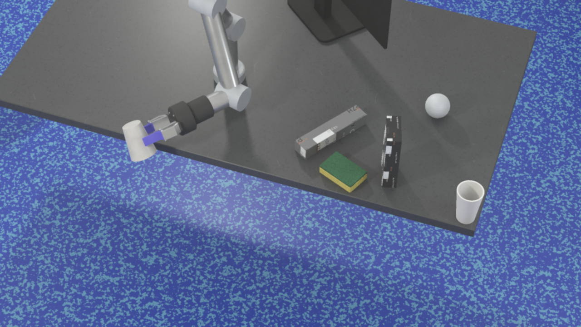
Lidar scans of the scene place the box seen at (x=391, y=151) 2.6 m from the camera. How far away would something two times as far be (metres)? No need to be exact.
That comes to 5.2 m.
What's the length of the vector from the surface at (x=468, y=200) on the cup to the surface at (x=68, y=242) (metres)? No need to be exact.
Taking depth into account, the surface at (x=468, y=200) on the cup and the surface at (x=68, y=242) are 1.3 m apart.
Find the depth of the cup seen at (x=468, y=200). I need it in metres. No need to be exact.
Along the camera's viewing axis, the cup seen at (x=468, y=200) is 2.6 m out.
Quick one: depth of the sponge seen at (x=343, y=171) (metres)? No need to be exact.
The camera is separated from the sponge seen at (x=343, y=171) by 2.7 m.
